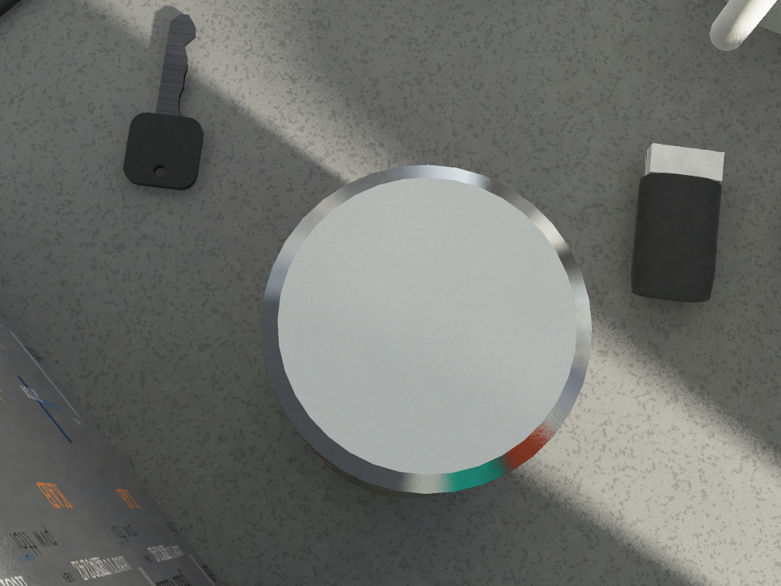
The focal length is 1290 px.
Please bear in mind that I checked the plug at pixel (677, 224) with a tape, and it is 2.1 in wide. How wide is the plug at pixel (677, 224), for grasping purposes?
2.1 in
